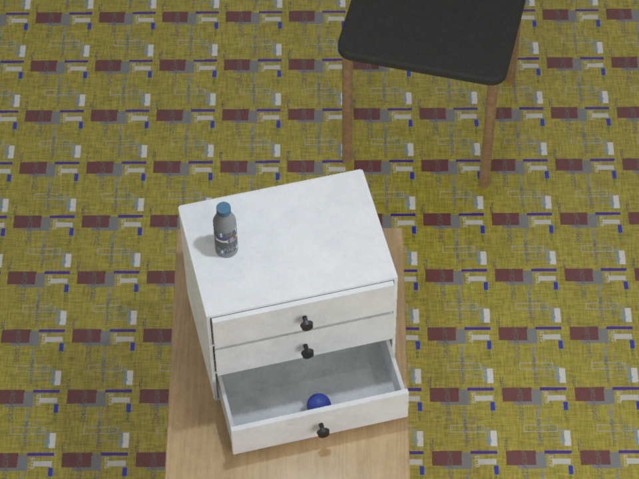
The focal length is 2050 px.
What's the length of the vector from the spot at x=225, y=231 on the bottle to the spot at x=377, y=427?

0.57 m

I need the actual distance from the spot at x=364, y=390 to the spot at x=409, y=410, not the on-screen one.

0.71 m

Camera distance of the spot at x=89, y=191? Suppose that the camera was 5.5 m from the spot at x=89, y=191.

5.5 m

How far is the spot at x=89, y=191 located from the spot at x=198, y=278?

1.37 m

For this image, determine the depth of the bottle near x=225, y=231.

4.15 m

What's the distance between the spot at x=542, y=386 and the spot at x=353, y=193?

1.05 m

